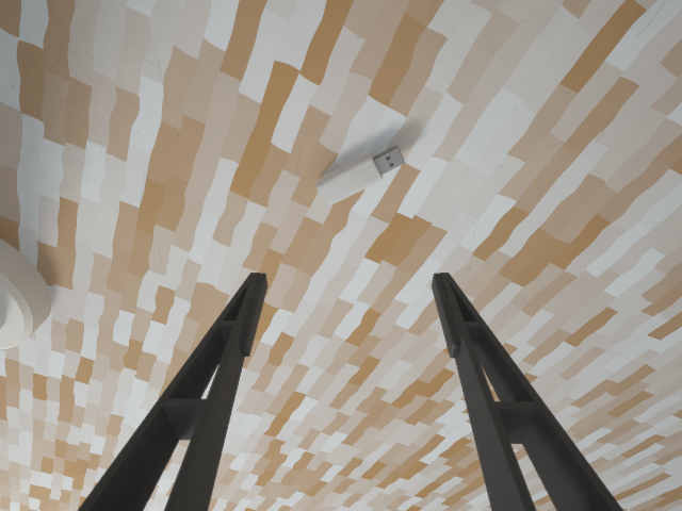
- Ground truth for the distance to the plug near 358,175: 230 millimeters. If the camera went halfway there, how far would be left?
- It works out to 115 millimeters.
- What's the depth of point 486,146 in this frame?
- It's 230 millimeters away.
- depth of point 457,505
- 485 millimeters from the camera.
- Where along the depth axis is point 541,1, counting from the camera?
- Depth: 189 millimeters.
